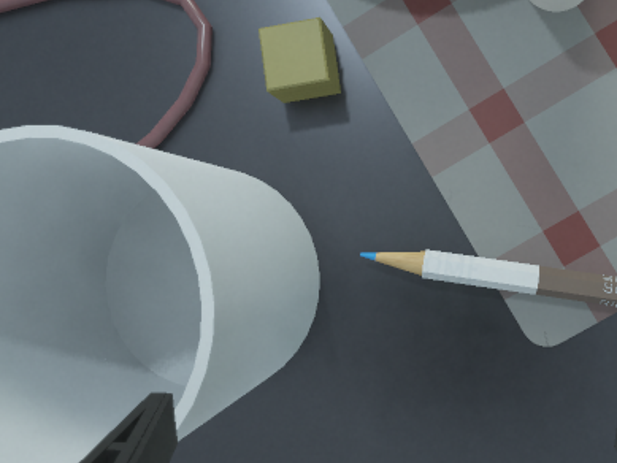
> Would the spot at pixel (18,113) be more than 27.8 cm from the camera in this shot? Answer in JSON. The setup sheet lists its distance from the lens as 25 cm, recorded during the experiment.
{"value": false}
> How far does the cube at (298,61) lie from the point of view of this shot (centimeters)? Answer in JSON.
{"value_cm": 20.4}
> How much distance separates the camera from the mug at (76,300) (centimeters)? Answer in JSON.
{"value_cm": 22.1}
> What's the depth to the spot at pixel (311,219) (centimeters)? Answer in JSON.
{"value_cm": 22.4}
